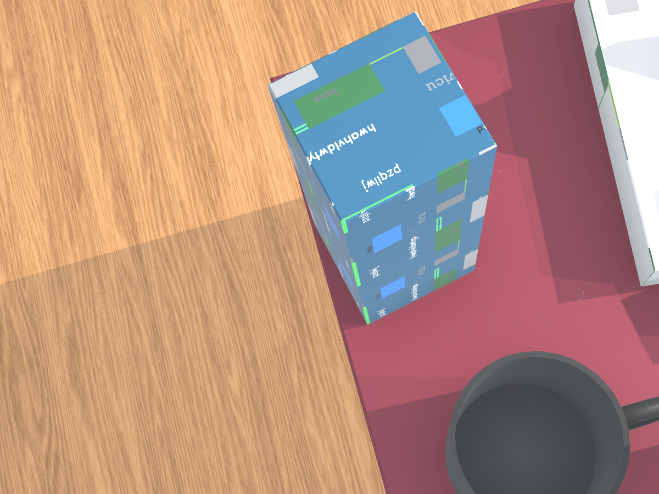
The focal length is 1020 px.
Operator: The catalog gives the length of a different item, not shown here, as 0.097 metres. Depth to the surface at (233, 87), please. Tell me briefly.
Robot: About 1.515 metres from the camera.
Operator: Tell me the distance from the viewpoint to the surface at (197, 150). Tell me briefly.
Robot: Around 1.492 metres.
